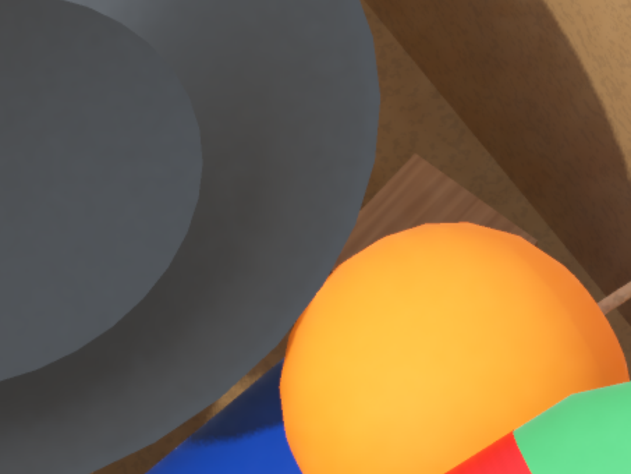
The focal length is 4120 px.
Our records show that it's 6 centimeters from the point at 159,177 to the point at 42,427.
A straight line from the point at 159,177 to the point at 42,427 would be 6 centimeters long.
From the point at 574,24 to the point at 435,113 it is 9 centimeters.
